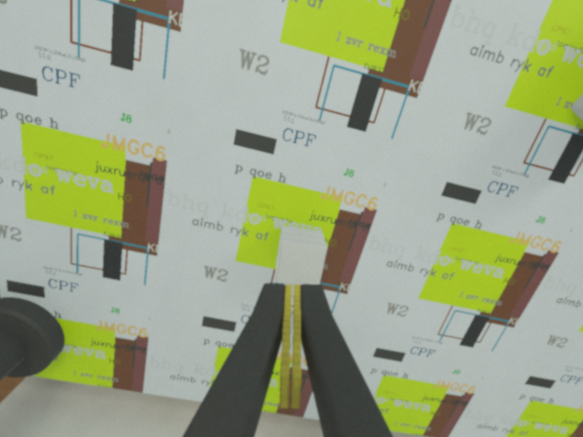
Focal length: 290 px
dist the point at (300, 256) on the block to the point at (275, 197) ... 6.1 centimetres.
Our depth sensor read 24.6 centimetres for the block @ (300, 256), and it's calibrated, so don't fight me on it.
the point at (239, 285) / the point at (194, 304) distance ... 5.4 centimetres.
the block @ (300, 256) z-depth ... 24.6 centimetres.
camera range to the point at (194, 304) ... 30.5 centimetres.
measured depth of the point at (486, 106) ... 24.7 centimetres.
